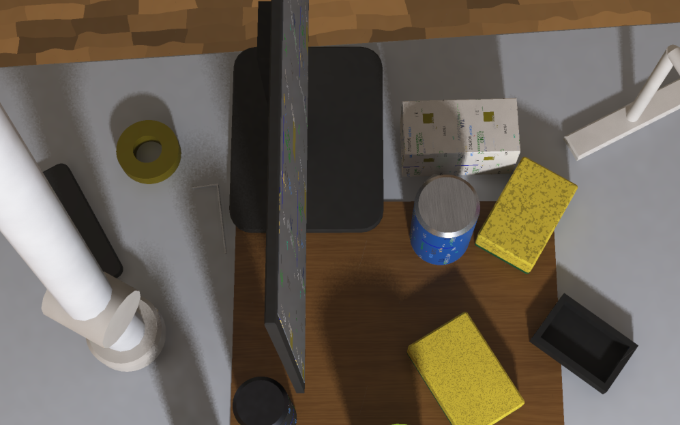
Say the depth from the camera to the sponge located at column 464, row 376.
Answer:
It's about 1136 mm away.
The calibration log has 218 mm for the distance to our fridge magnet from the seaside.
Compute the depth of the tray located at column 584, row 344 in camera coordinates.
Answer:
Around 1172 mm.
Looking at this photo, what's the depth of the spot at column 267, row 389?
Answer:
Close to 1036 mm.
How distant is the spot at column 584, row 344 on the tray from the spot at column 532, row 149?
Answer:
roughly 227 mm
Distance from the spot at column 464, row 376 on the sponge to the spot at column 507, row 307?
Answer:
Straight line: 100 mm.
